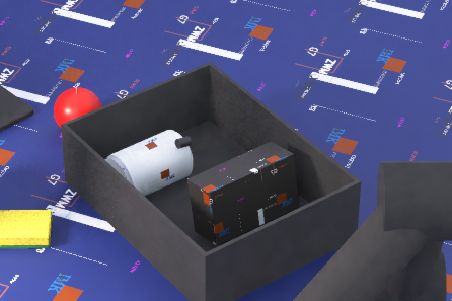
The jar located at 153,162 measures 0.08 m across.
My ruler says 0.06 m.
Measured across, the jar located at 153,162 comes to 0.06 m.
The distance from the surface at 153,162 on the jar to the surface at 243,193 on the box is 0.12 m.
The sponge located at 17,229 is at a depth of 1.91 m.
